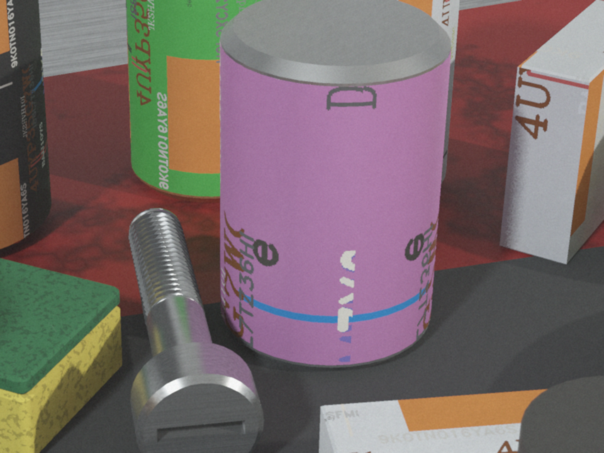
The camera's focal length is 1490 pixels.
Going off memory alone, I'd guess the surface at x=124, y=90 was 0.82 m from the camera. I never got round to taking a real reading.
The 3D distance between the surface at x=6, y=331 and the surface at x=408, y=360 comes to 0.137 m.
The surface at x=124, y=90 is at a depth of 0.701 m.
